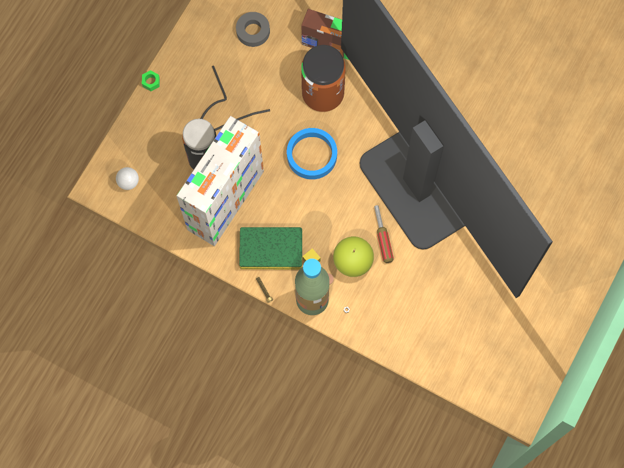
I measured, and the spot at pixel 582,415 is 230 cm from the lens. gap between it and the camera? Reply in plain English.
I'll go with the given 230 cm.
